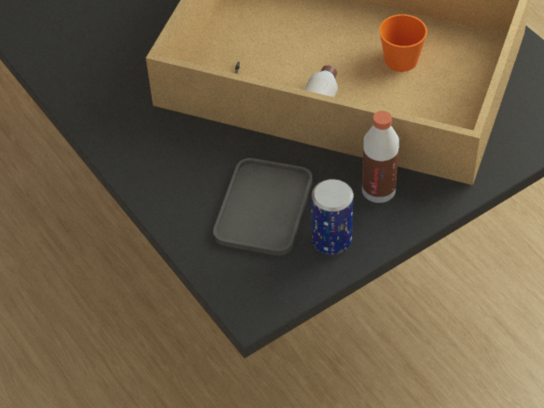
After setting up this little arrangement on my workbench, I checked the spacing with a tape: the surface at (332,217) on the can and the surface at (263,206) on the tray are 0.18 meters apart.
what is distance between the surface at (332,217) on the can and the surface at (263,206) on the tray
0.18 meters
